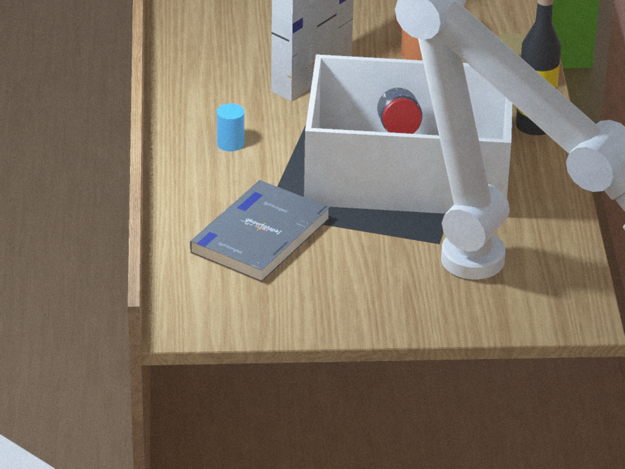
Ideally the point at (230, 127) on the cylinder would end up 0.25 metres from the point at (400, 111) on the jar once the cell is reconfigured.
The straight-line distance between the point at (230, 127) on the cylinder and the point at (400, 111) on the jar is 0.34 metres.
